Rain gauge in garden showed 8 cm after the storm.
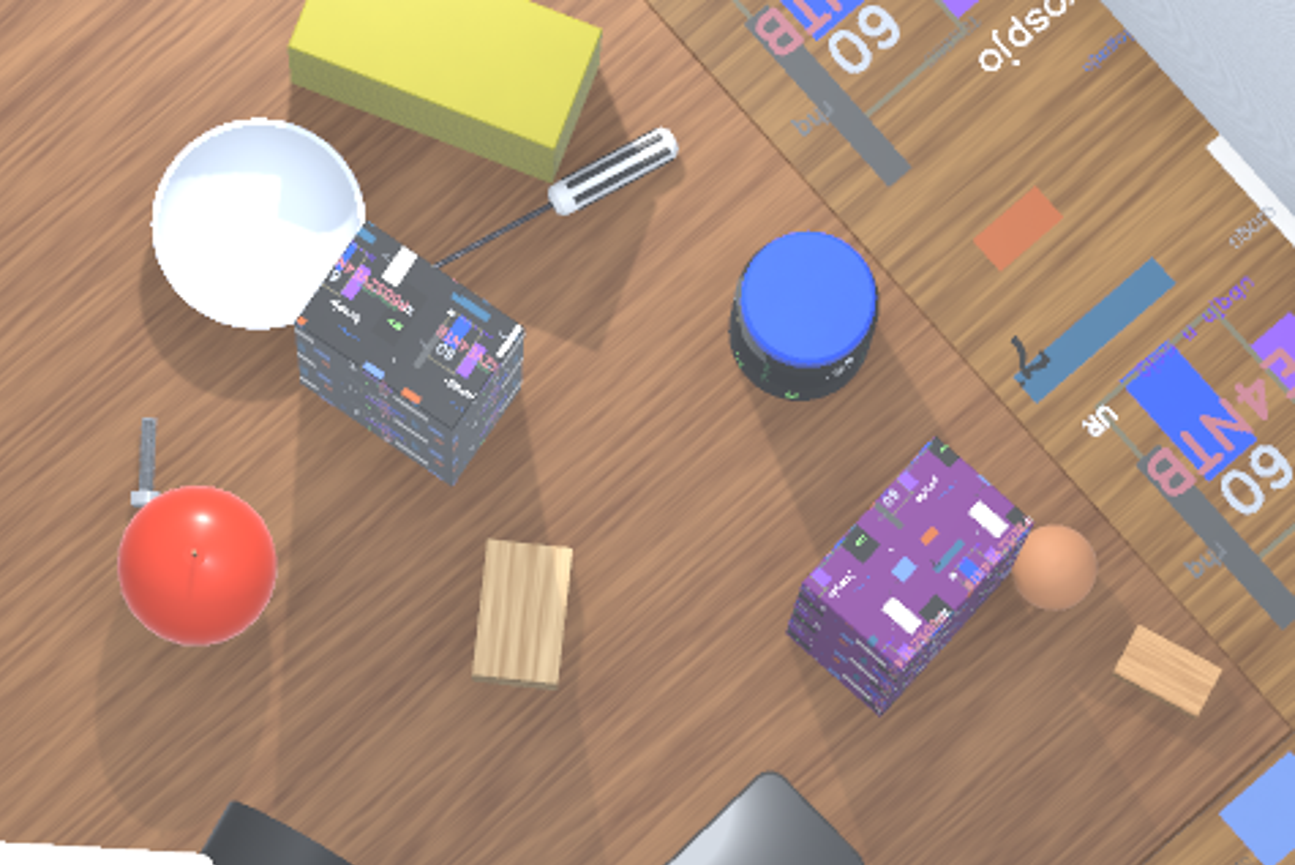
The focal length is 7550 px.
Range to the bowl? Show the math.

Real size ≈ 9.5 cm
Endpoints: (172, 163), (326, 271)
Size in the image = √((326 − 172)² + (271 − 163)²) = 188 px
Depth = focal length × real size ÷ size in the image = 7550 × 9.5 ÷ 188 = 381.5 cm
